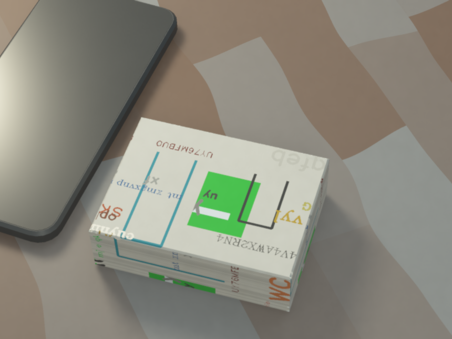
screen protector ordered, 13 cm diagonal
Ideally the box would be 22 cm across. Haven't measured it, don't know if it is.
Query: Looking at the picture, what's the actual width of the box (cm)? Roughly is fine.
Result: 9
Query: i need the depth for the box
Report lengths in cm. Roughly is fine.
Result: 49
